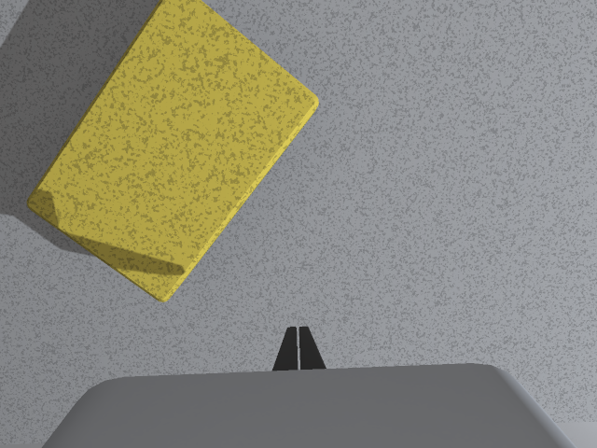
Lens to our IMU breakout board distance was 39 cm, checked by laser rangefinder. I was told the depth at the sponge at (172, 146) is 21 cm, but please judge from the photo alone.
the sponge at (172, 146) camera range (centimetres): 17.6
